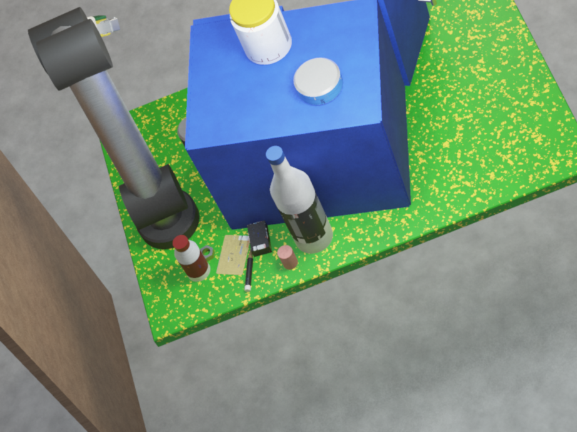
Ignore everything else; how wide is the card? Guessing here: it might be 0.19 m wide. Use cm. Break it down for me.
Depth ≈ 282.1 cm
Endpoints: (220, 252), (245, 257)
Size in pixels = √((245 - 220)² + (257 - 252)²) = 25 px
Focal length ≈ 1450 px
Real size = depth × size in pixels / focal length = 282.1 × 25 / 1450 = 4.9 cm
